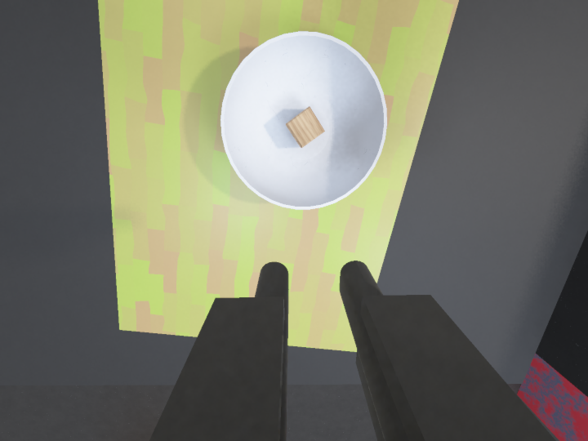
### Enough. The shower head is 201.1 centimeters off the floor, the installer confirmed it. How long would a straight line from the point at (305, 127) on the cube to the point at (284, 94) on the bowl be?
5 centimeters.

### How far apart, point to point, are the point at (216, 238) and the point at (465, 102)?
34.2 centimeters.

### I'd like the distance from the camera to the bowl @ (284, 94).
27.2 centimeters.

